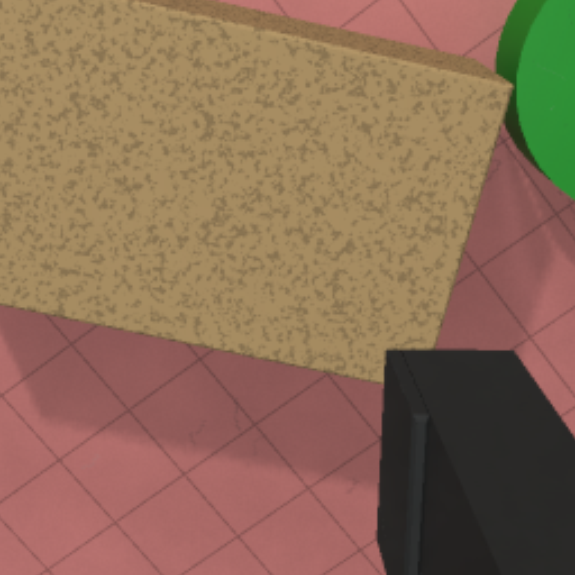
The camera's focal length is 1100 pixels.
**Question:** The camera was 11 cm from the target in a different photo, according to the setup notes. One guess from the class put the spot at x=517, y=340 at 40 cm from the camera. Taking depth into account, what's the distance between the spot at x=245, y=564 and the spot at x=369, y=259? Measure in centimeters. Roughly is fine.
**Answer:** 11

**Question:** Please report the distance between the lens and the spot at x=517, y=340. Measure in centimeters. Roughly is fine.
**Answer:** 29

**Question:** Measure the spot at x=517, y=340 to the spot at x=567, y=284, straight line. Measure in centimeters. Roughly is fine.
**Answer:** 2

